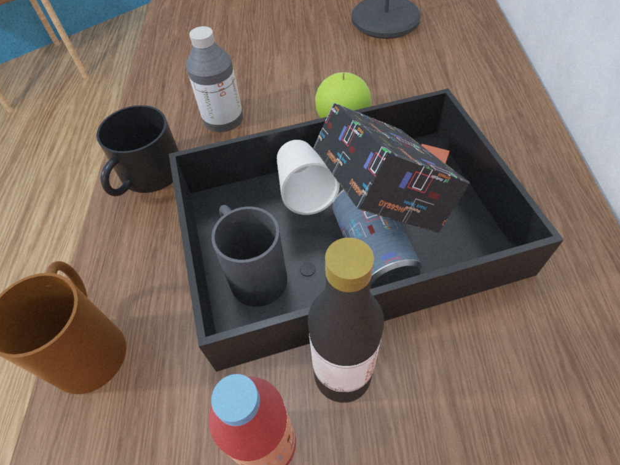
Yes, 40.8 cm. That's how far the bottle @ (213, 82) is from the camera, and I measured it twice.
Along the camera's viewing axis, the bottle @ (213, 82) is 40.8 cm out.
